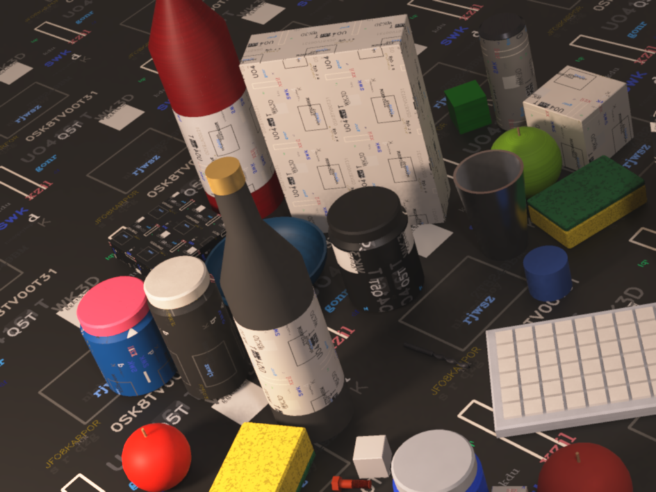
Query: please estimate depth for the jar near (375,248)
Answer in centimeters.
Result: 129.3
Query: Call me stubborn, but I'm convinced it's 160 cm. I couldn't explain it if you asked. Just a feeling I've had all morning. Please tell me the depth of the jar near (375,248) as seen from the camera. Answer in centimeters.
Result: 129.3
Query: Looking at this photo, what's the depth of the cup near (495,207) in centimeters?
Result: 131.2
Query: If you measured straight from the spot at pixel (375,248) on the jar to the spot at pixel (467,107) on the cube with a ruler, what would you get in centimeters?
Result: 31.7
